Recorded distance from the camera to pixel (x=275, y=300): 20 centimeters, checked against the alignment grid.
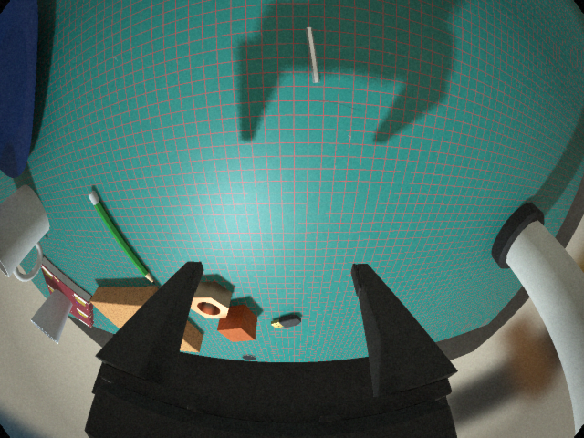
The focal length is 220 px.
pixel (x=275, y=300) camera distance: 20 centimeters.
